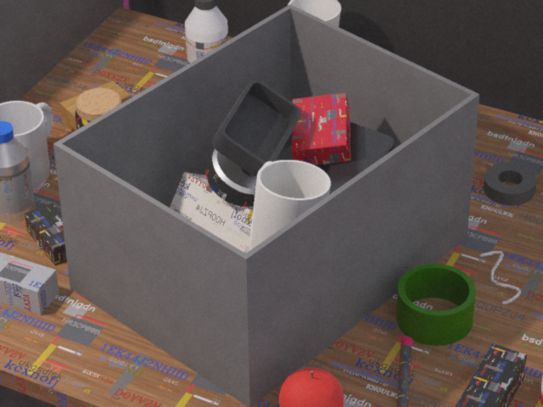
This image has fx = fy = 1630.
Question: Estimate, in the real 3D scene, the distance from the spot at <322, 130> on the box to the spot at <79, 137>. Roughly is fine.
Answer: 0.3 m

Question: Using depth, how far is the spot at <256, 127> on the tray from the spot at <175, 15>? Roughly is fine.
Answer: 0.6 m

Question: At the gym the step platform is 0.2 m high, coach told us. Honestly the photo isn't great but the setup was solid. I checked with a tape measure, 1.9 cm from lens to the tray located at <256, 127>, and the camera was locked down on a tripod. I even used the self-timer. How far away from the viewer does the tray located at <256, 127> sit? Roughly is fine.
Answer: I think there's been a mix-up: it looks like 1.9 m, not 1.9 cm.

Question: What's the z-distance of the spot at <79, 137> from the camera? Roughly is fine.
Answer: 1.9 m

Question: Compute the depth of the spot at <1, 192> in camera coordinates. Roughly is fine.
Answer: 2.1 m

